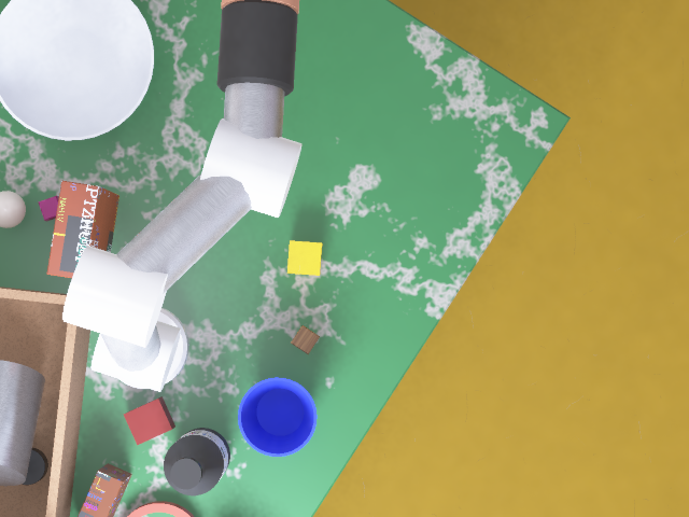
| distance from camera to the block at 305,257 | 2.17 meters. |
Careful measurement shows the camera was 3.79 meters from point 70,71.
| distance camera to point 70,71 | 3.79 meters. |
